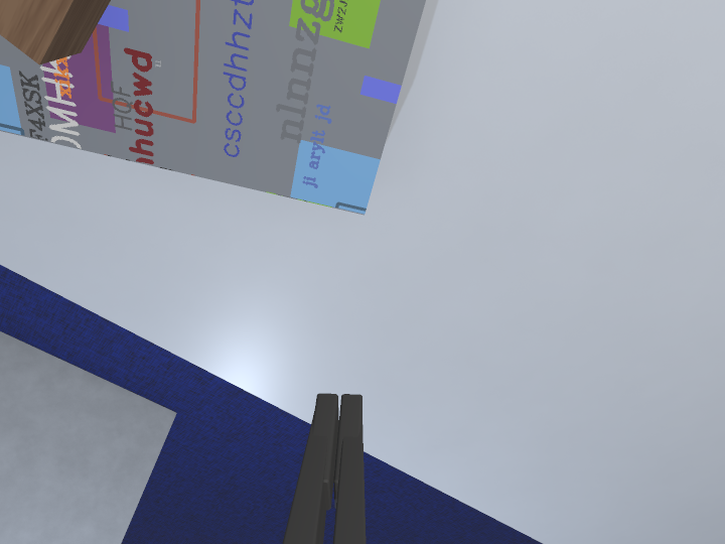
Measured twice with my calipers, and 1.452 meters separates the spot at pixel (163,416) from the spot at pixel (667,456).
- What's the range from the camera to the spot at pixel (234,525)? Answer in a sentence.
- Measured from the camera, the spot at pixel (234,525) is 1.945 meters away.
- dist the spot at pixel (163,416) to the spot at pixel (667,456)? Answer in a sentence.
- A straight line from the spot at pixel (163,416) to the spot at pixel (667,456) would be 1.452 meters long.
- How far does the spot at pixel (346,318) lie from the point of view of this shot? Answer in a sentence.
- In camera coordinates, the spot at pixel (346,318) has a depth of 0.299 meters.
